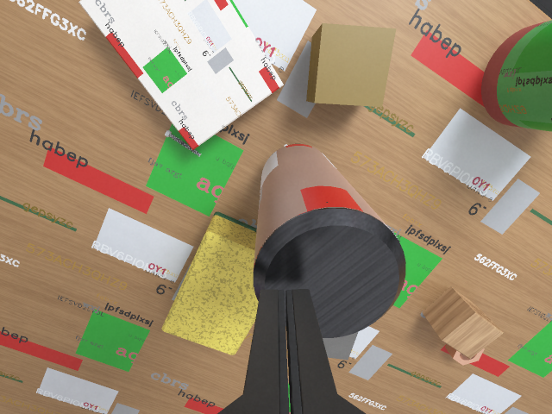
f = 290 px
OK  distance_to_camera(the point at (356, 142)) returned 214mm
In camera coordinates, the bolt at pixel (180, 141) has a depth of 208mm.
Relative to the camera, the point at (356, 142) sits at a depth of 214mm.
